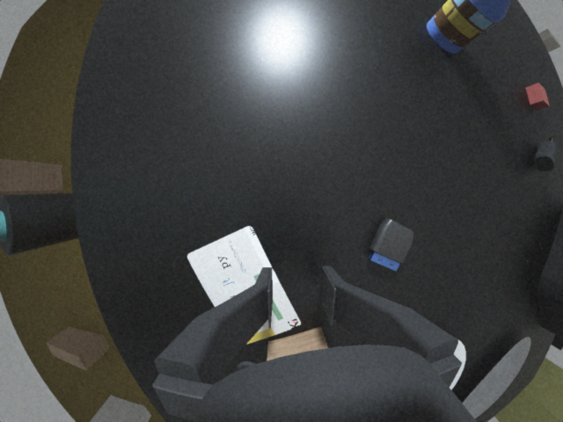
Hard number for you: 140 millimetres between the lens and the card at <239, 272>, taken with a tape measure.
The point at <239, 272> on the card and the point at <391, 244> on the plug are 102 millimetres apart.
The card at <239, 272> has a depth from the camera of 140 millimetres.
